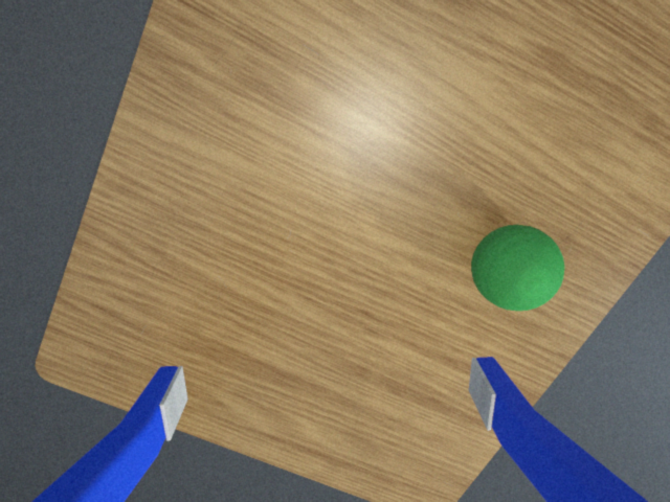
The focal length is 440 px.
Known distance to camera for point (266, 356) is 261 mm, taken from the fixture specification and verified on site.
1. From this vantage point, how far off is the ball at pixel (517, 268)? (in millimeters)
Approximately 200 mm.
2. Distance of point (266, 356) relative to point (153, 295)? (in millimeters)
Approximately 72 mm.
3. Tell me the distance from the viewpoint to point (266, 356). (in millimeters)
261 mm.
